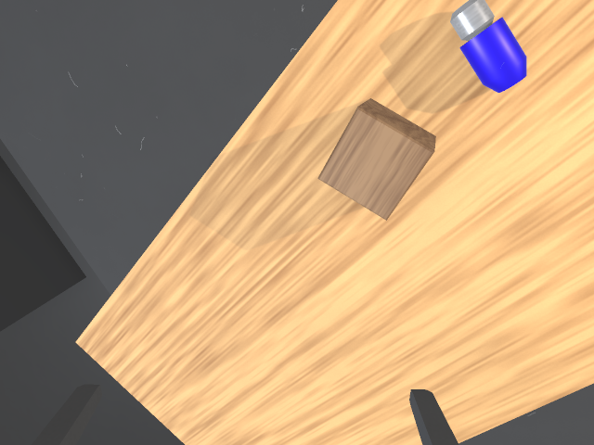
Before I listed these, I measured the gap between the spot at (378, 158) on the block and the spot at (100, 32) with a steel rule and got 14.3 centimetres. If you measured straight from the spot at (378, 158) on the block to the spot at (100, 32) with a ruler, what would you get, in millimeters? 143 mm
